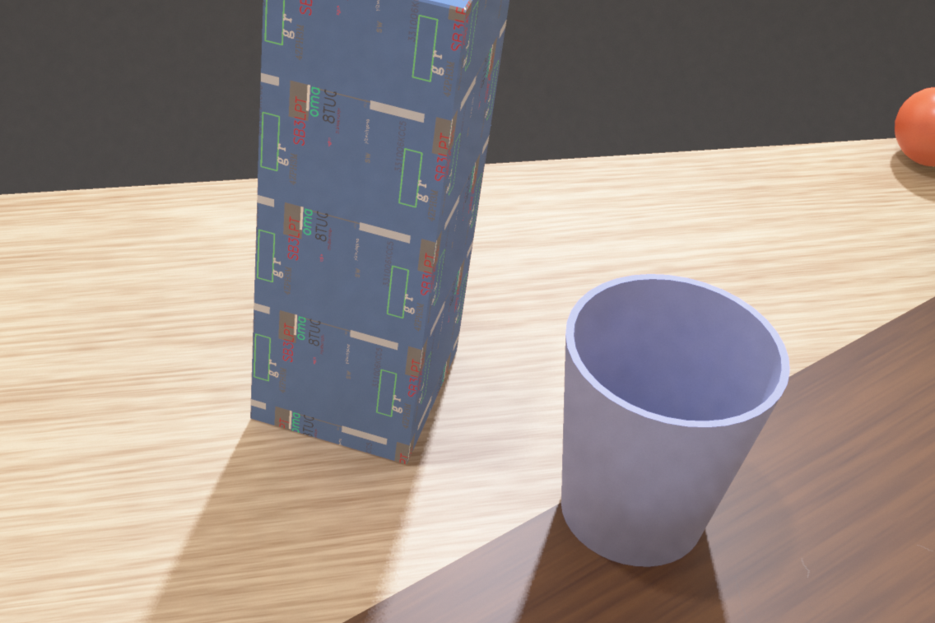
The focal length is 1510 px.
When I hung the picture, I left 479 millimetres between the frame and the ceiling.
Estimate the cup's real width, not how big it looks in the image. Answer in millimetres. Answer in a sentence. In reality, the cup is 75 millimetres wide.
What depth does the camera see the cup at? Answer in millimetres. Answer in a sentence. The cup has a depth from the camera of 607 millimetres.
